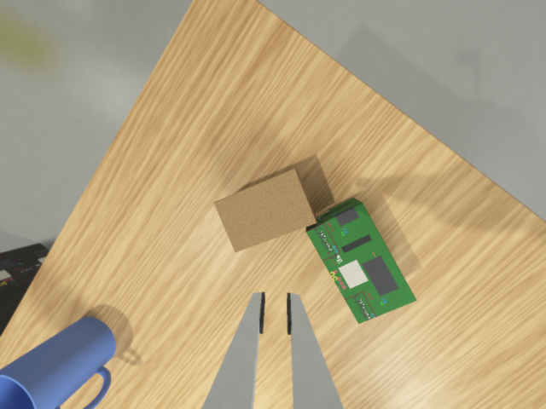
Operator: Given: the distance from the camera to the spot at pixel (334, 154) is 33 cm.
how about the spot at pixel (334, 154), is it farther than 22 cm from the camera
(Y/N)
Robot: Y
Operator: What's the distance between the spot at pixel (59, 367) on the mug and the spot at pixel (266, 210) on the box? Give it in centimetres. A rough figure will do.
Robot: about 40 cm
